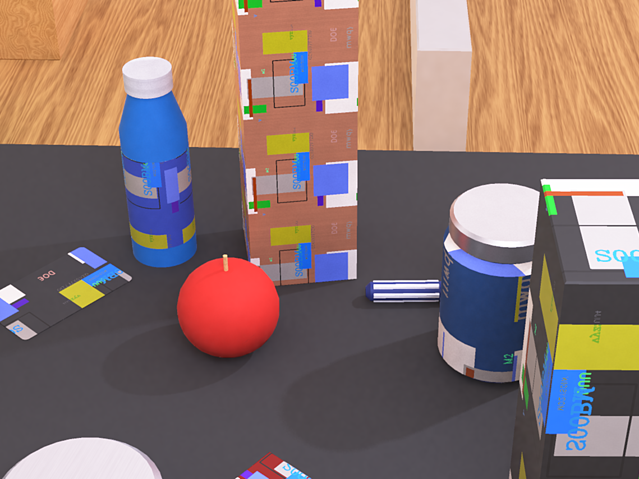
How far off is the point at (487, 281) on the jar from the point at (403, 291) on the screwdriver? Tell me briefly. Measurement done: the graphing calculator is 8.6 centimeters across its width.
Just about 11.1 centimeters.
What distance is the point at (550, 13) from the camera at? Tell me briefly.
I'd say 314.5 centimeters.
